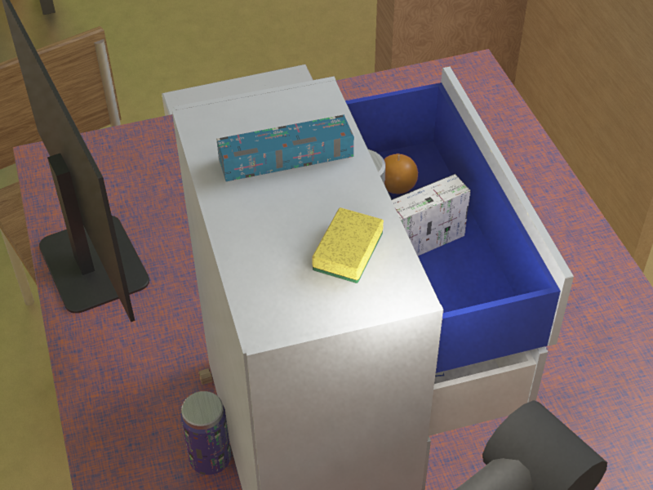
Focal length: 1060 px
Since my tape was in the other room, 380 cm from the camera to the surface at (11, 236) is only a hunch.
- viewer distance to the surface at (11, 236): 281 cm.
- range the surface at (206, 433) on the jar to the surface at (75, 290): 52 cm.
